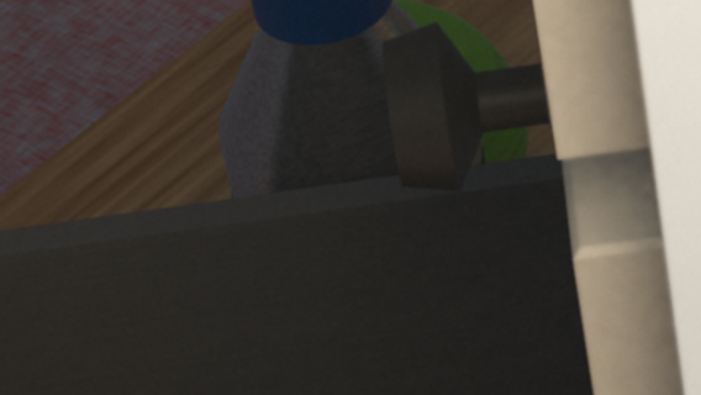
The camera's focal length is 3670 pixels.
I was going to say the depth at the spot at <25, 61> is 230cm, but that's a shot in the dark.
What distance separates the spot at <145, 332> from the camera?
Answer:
Relative to the camera, the spot at <145, 332> sits at a depth of 76.2cm.
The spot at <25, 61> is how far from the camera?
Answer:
The distance from the camera to the spot at <25, 61> is 208cm.
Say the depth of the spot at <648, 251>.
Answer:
Seen from the camera, the spot at <648, 251> lies at a depth of 46.1cm.
